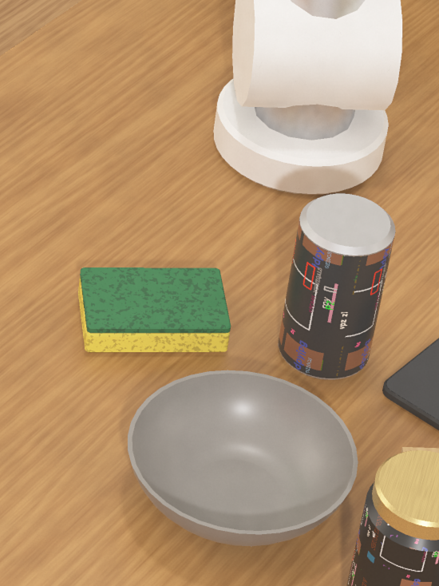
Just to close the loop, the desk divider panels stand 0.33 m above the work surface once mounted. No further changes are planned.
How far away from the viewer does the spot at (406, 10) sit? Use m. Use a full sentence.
The depth of the spot at (406, 10) is 1.93 m.

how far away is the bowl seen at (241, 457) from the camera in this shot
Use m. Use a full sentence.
The camera sees the bowl seen at (241, 457) at a depth of 1.48 m.

